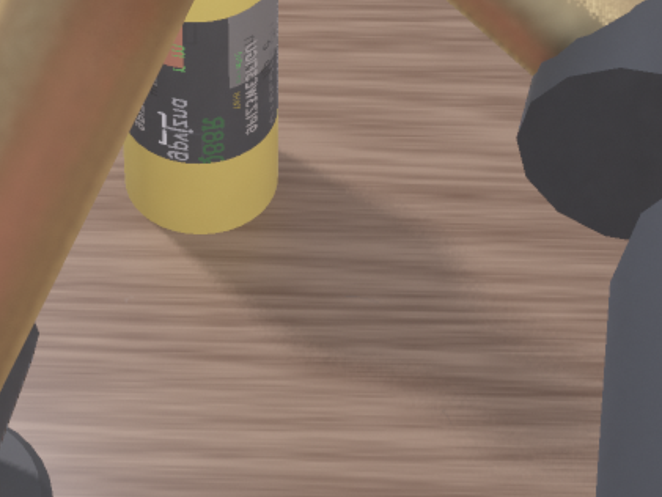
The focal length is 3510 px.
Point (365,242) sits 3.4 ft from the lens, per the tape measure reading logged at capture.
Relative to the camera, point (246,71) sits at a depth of 3.3 ft.
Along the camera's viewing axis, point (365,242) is 3.4 ft out.
